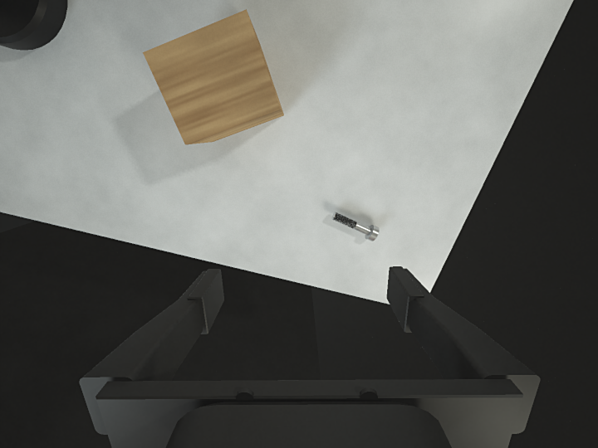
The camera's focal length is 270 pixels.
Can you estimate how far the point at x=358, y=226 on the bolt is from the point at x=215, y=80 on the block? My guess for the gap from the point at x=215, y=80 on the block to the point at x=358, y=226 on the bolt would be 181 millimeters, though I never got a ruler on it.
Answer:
166 millimeters.
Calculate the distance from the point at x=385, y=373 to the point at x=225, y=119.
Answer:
1577 millimeters.
